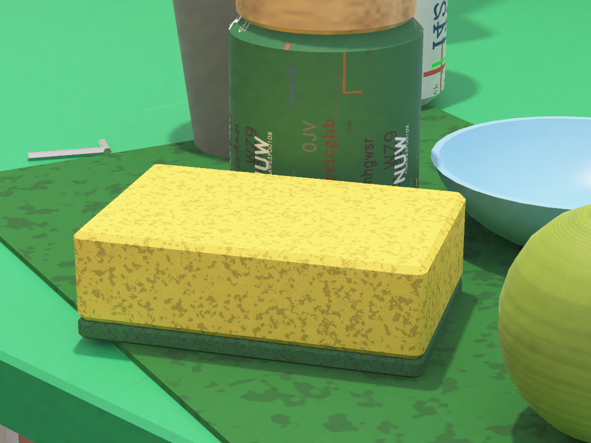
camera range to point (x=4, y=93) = 80 cm
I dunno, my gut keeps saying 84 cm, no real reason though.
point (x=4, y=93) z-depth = 80 cm
